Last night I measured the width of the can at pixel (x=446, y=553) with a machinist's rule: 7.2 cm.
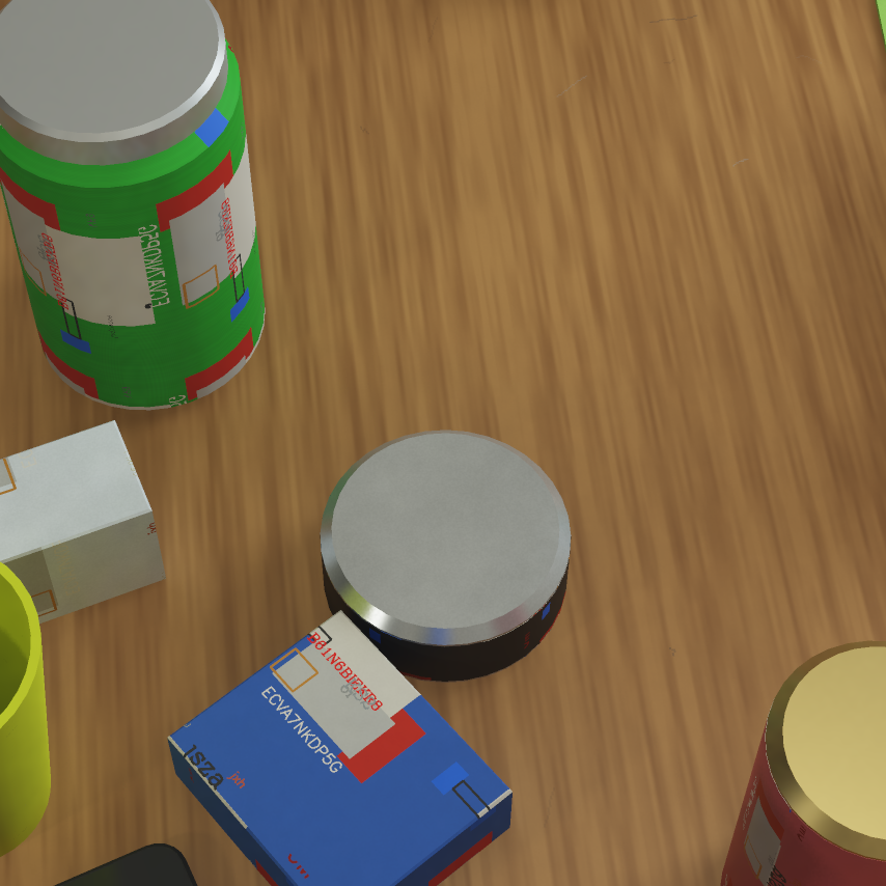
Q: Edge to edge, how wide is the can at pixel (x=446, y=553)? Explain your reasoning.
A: Actual span = 7.2 cm (given)
Answer: 7.2 cm
